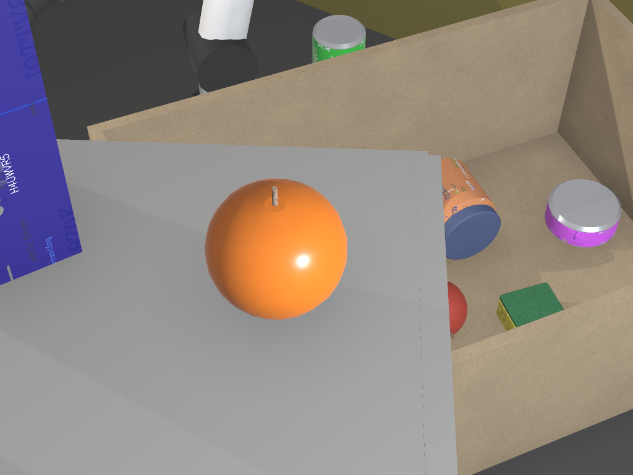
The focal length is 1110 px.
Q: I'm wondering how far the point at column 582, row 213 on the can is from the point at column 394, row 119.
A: 0.245 m
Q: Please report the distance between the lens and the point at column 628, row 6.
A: 1.543 m
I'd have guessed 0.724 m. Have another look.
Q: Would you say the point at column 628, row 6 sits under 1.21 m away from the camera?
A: no
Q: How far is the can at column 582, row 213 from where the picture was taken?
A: 1.285 m
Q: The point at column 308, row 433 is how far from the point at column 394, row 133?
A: 0.848 m
